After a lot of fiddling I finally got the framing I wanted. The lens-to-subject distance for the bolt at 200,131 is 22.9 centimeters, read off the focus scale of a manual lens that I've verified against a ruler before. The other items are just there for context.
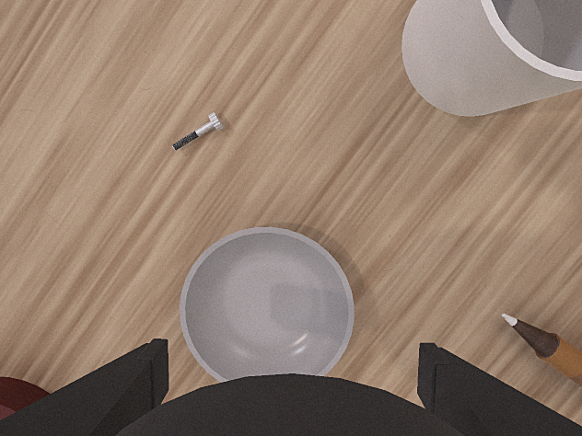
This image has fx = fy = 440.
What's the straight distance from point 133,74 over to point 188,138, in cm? 4.6
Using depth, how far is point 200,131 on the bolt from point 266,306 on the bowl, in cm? 10.2
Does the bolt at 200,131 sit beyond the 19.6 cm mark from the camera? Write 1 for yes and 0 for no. 1
